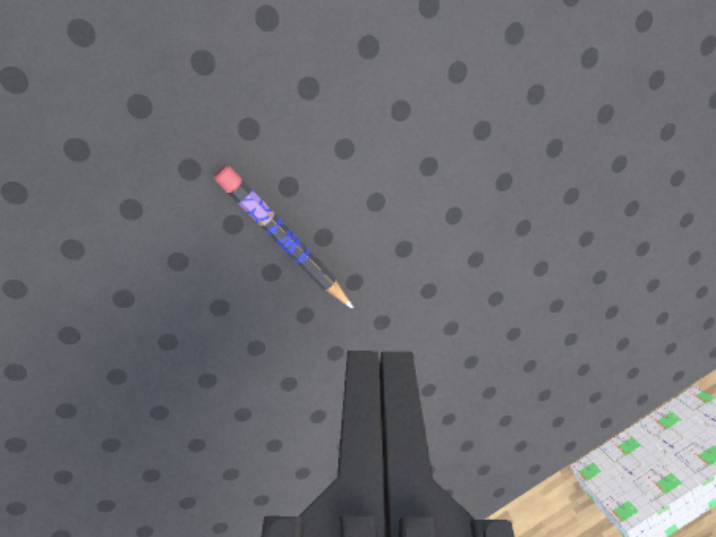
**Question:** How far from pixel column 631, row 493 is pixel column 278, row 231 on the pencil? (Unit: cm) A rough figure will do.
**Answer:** 180

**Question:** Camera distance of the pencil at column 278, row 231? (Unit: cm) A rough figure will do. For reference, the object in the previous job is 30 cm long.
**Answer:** 21

